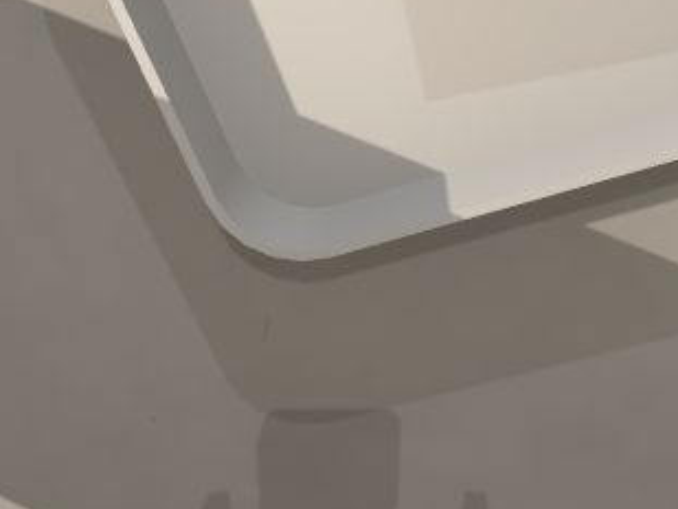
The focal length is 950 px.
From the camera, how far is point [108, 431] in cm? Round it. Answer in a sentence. In camera coordinates, point [108, 431] has a depth of 31cm.
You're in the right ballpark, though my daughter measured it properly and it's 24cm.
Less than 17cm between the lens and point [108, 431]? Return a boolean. false
